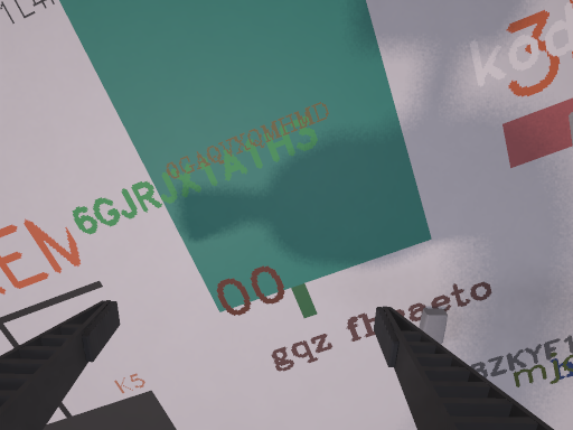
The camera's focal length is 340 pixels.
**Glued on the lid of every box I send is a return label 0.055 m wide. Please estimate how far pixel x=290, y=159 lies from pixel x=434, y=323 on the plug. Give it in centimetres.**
Measured point to point, pixel x=434, y=323 on the plug and pixel x=290, y=159 are 11.2 centimeters apart.

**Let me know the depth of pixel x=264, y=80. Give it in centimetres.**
Pixel x=264, y=80 is at a depth of 14.8 centimeters.

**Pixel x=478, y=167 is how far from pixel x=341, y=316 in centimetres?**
Taking depth into account, pixel x=341, y=316 and pixel x=478, y=167 are 10 centimeters apart.

